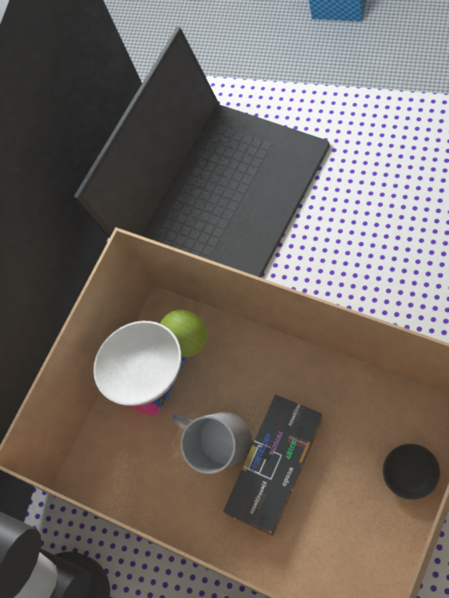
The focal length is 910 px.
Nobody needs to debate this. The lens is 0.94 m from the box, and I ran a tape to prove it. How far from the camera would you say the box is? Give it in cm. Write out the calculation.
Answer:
Distance from the camera ≈ 94.0 cm (from the question)
No estimate is needed, so the answer is 94.0 cm.
